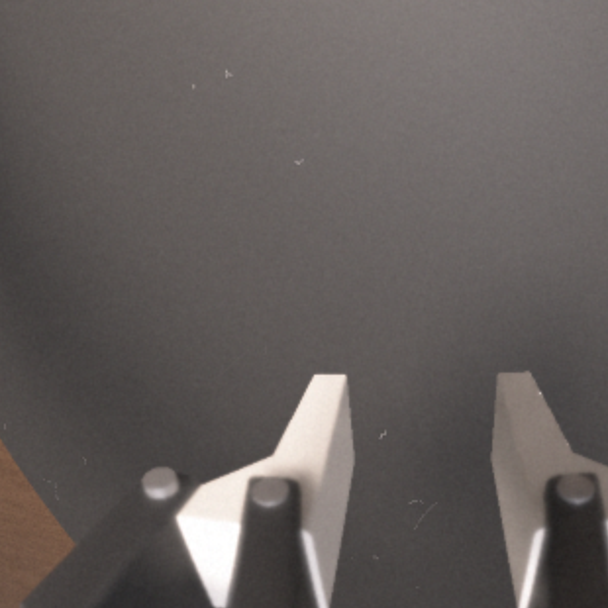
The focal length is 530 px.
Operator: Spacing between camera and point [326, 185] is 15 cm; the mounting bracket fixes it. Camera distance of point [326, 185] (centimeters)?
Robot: 15 cm.
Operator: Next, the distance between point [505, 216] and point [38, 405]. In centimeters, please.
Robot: 23.1 cm.
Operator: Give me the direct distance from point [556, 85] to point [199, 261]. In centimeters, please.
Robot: 12.3 cm.
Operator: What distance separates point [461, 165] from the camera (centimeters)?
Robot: 13.7 cm.
